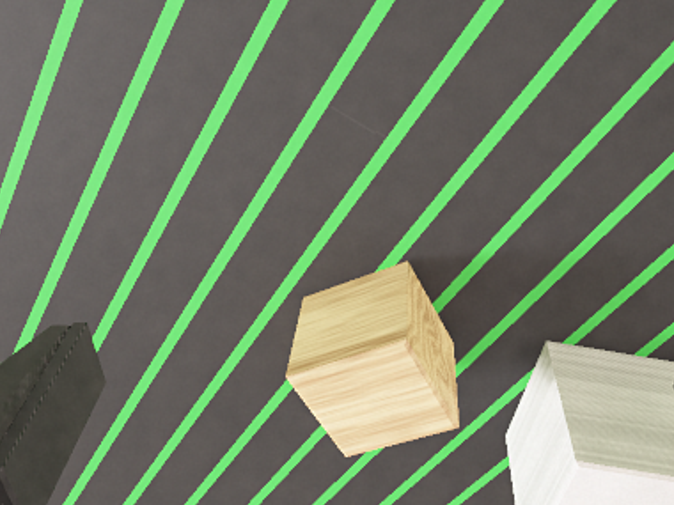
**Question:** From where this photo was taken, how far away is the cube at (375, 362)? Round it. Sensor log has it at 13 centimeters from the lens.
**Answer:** 13 centimeters.

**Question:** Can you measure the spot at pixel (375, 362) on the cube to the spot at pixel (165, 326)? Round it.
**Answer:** Roughly 6 centimeters.

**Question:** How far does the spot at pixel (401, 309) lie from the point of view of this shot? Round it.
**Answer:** Roughly 13 centimeters.

